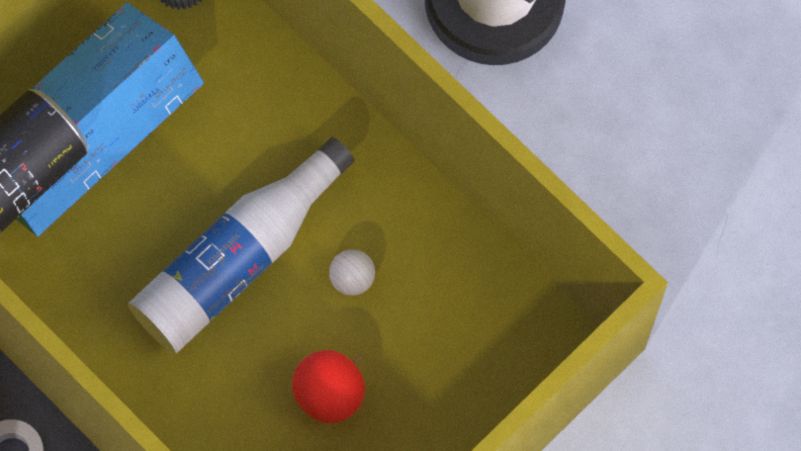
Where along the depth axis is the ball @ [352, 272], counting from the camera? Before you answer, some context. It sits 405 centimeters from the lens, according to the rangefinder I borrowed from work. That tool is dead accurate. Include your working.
Depth: about 405.0 cm (from the question)
No estimate is needed, so the answer is 405.0 cm.
